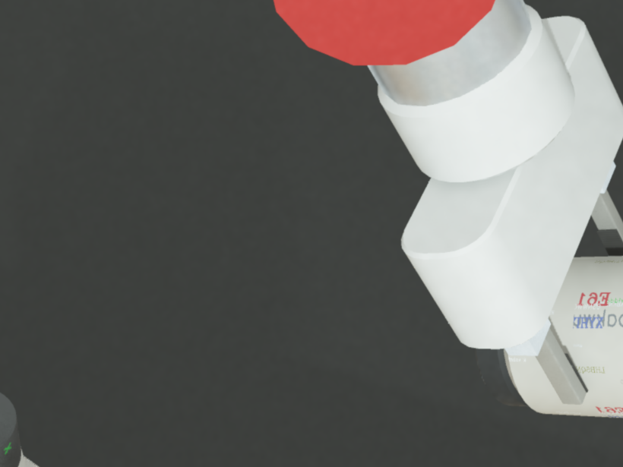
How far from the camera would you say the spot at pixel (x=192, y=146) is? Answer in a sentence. The z-distance from the camera to the spot at pixel (x=192, y=146) is 80.4 inches.
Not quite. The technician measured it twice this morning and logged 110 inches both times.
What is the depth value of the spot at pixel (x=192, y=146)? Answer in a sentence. The spot at pixel (x=192, y=146) sits 110 inches from the camera.
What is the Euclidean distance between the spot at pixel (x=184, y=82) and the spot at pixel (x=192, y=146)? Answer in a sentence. From the spot at pixel (x=184, y=82) to the spot at pixel (x=192, y=146) it is 9.2 inches.
